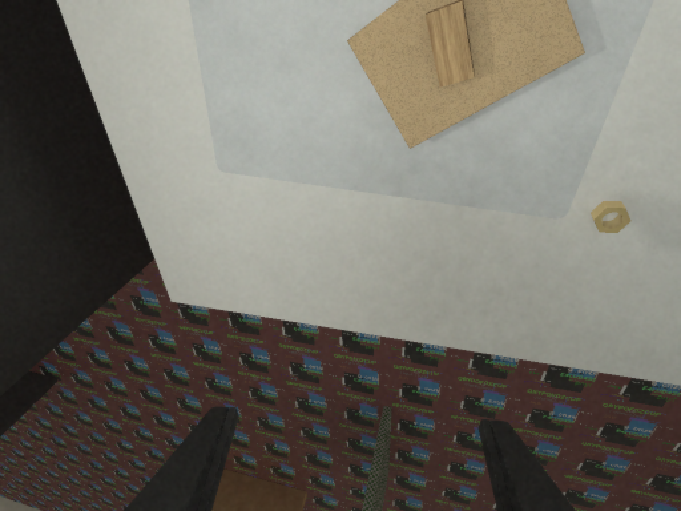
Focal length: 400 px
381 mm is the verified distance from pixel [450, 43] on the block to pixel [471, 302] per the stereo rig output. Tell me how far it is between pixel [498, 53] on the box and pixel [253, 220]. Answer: 406 mm
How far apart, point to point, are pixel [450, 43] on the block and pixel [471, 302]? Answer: 381 mm
